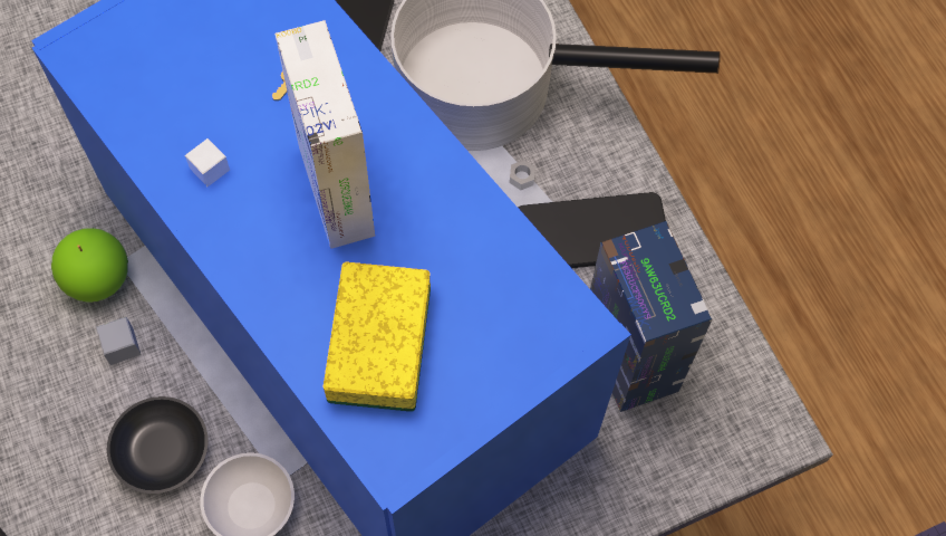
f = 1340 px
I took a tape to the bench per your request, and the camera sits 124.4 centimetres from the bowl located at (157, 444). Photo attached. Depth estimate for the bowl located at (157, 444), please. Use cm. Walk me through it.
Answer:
Depth = 124.4 cm (your figure)
There's nothing to calculate: the depth is 124.4 cm.
